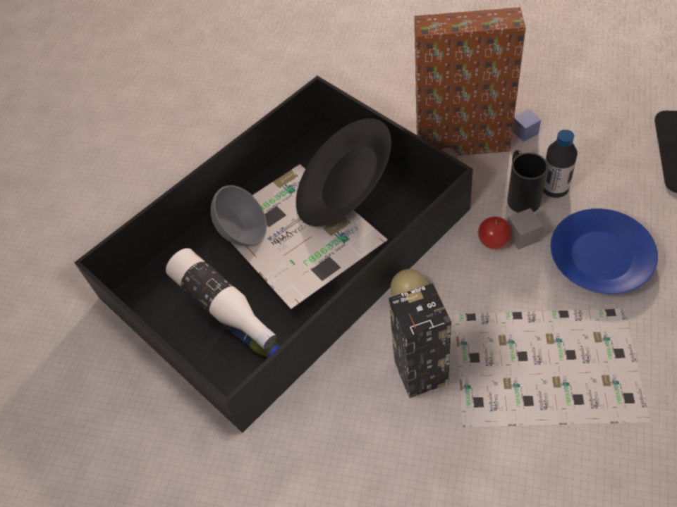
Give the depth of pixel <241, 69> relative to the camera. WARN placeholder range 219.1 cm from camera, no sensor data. 173.1 cm.
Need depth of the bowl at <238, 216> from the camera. 141.1 cm.
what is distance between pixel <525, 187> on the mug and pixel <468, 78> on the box 22.6 cm.
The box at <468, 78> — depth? 134.4 cm.
